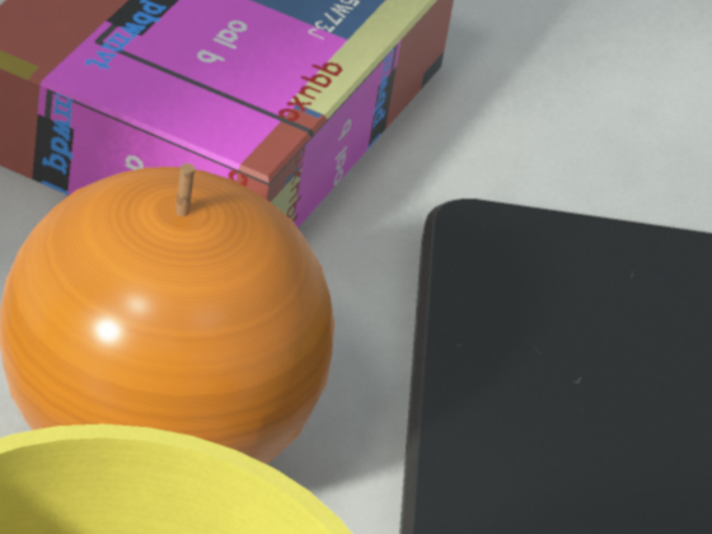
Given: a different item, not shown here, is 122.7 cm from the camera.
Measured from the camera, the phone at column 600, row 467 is 60.5 cm away.
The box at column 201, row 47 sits 66 cm from the camera.
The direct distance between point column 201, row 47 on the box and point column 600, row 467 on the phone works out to 12.6 cm.
